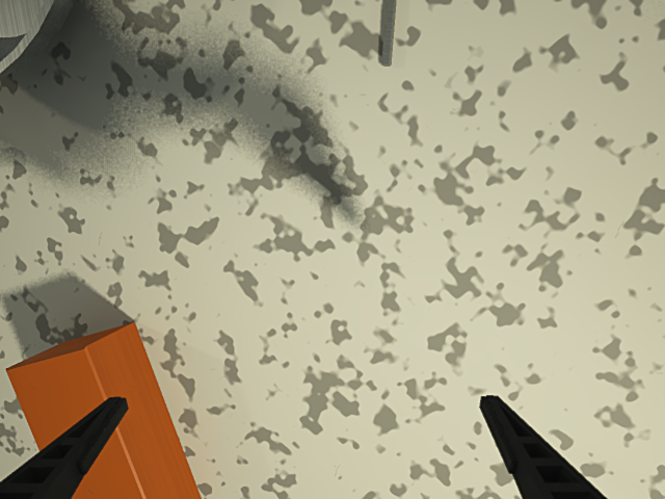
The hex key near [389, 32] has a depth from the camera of 150 millimetres.
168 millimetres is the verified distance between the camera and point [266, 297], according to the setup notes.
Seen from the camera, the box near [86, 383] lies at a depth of 156 millimetres.
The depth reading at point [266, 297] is 168 millimetres.
